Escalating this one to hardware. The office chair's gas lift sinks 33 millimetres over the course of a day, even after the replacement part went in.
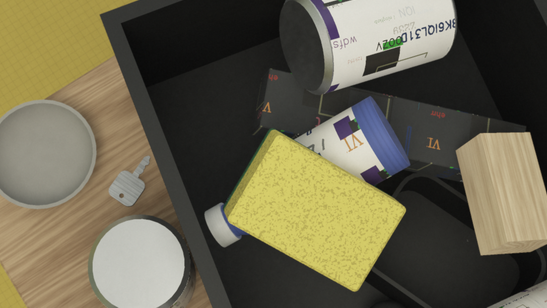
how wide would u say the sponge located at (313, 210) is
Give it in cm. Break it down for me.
Depth ~ 66.2 cm
Edges: (288, 254), (338, 166)
Size in pixels = sqrt((338 - 288)**2 + (254 - 166)**2) = 101 px
Focal length ~ 1000 px
Actual size = depth * size in pixels / focal length = 66.2 * 101 / 1000 = 6.7 cm
